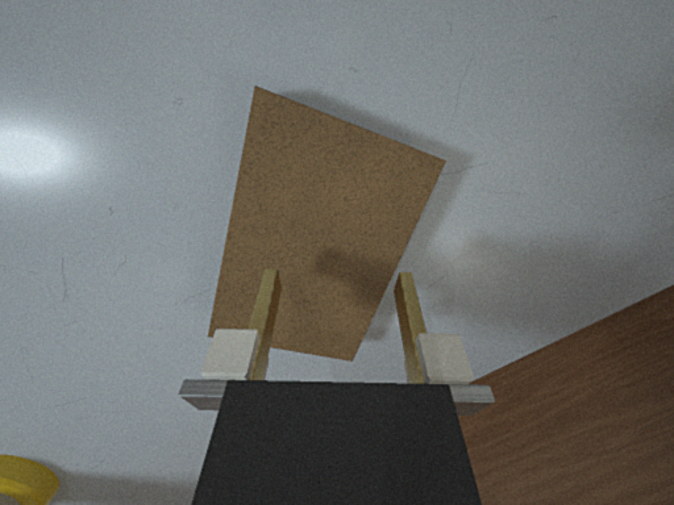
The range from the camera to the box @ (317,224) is 16.2 centimetres.
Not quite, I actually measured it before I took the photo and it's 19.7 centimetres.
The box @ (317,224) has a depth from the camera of 19.7 centimetres.
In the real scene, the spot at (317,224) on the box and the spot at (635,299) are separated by 40.1 centimetres, point to point.
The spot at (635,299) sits 31.2 centimetres from the camera.
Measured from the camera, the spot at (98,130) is 18.5 centimetres away.
